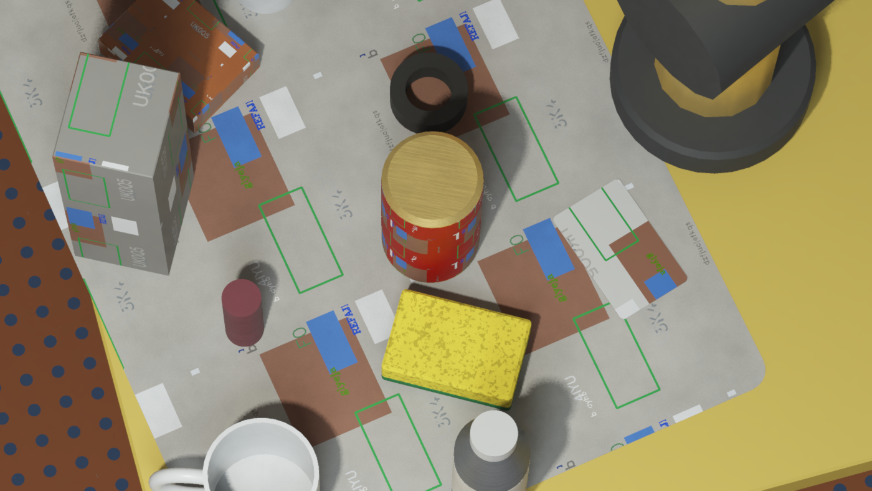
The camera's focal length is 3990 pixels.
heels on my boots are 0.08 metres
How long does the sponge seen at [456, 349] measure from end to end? About 0.09 metres.
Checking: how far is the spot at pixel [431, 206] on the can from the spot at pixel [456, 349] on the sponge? About 0.12 metres.
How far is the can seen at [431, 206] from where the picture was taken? About 2.56 metres.
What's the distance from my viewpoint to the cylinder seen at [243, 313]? About 2.6 metres.
